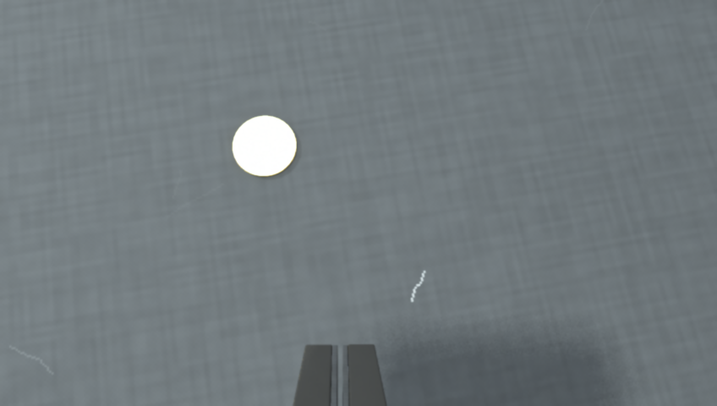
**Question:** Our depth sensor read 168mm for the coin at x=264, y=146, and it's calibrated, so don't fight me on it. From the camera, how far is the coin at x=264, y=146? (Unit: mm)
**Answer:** 168 millimeters

